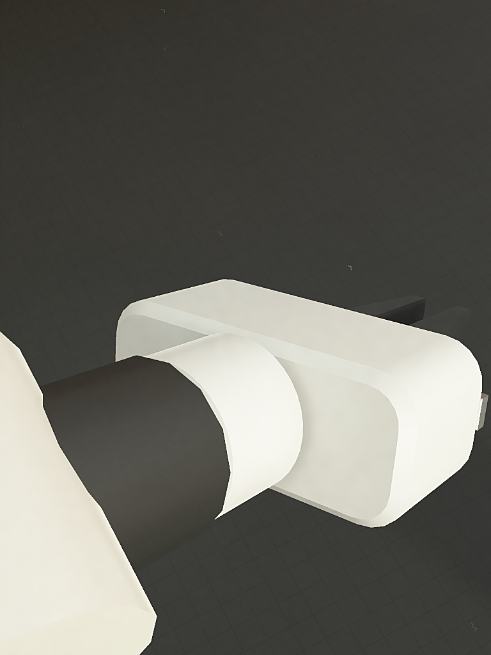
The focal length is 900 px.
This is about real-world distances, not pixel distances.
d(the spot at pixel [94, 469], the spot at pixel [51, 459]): 1.5 cm
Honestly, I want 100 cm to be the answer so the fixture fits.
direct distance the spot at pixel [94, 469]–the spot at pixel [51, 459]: 1.5 cm
